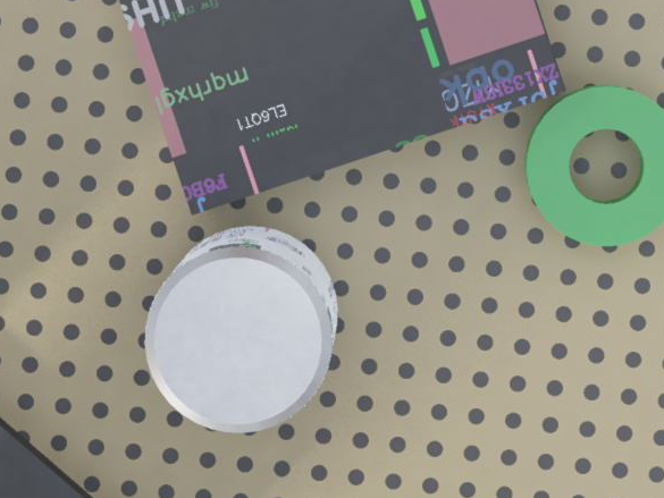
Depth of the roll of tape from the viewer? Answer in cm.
126.7cm

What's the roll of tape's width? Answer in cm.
6.9cm

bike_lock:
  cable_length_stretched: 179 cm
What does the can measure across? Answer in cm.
7.3cm

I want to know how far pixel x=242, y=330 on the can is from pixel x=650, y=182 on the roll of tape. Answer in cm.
19.9cm

